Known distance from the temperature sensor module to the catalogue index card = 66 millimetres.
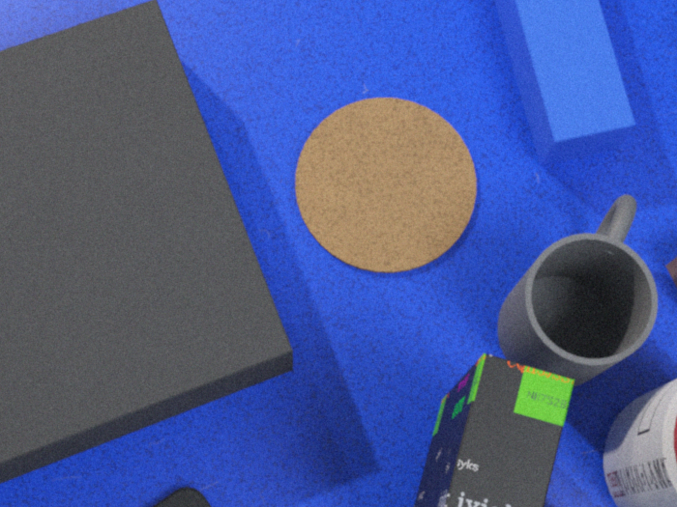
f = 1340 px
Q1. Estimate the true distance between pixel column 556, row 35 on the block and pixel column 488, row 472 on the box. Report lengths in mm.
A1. 281 millimetres

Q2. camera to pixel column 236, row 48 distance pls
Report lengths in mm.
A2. 768 millimetres

